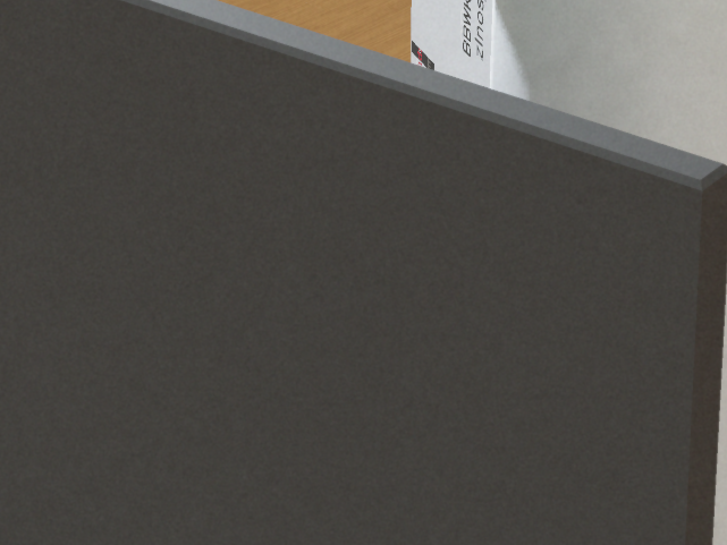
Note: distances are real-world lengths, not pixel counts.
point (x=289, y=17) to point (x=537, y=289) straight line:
2.73m
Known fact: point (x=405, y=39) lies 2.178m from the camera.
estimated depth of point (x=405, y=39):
2.178m
